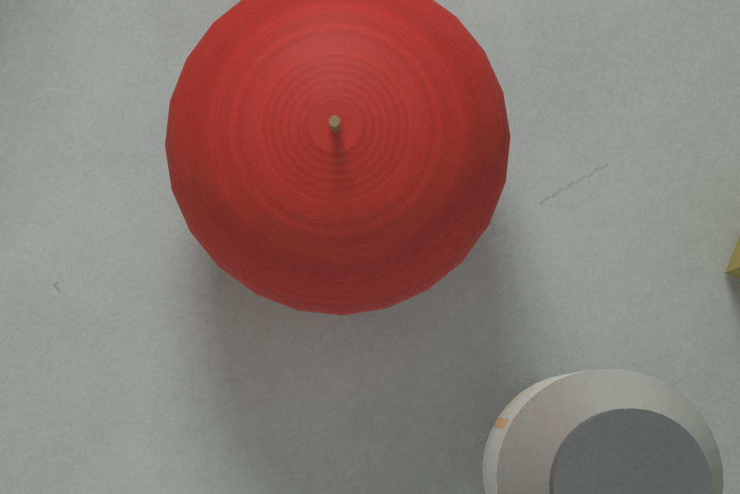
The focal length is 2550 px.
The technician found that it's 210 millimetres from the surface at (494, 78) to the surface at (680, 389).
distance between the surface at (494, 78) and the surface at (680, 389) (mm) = 210
